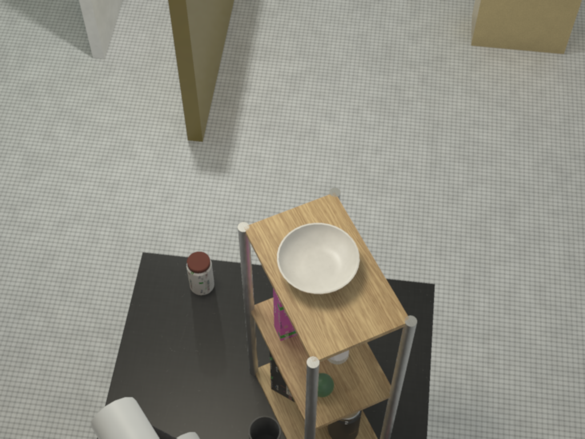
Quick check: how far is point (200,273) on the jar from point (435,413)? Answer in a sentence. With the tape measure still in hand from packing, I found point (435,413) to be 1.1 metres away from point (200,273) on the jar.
It comes to 1.1 metres.
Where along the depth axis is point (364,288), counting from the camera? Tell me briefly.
Depth: 1.78 metres.
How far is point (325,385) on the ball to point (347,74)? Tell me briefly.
2.16 metres
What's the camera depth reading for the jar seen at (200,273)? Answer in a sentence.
That's 2.41 metres.
